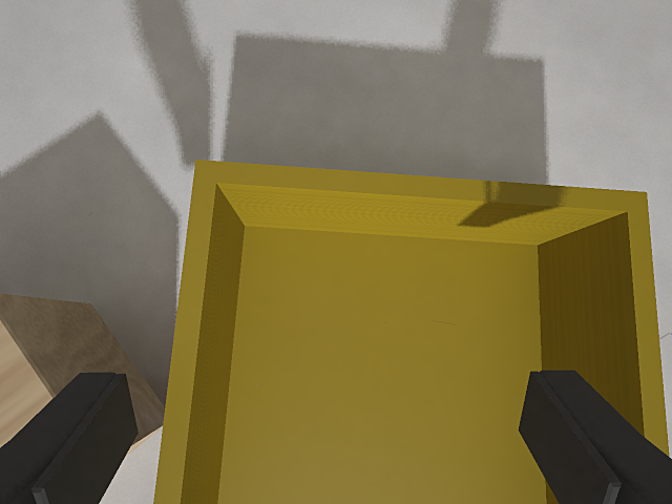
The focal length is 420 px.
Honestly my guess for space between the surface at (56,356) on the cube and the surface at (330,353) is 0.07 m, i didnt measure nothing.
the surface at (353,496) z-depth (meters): 0.16
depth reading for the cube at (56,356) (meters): 0.12
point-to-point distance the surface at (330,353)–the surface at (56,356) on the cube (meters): 0.09
